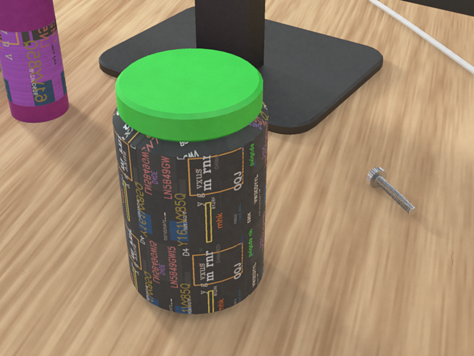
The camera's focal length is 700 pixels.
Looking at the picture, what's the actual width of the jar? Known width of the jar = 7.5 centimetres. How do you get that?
Real size ≈ 7.5 cm (your figure)
So the width is 7.5 cm.
